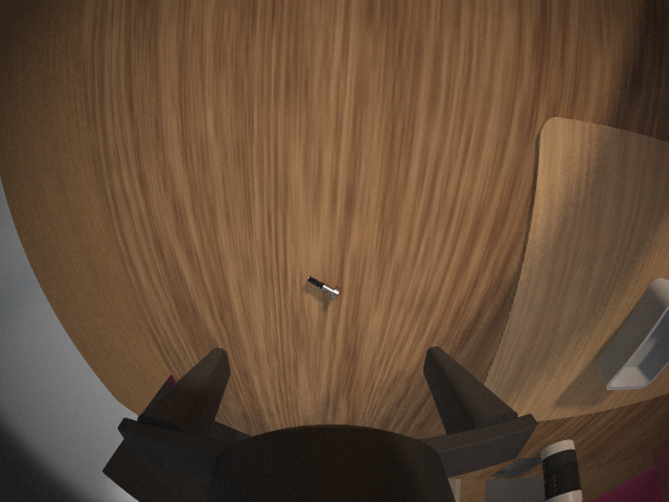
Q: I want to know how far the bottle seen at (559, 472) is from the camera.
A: 197 millimetres
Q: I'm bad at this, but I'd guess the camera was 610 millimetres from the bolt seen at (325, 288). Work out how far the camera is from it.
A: 183 millimetres
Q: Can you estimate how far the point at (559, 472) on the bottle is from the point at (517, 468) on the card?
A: 102 millimetres
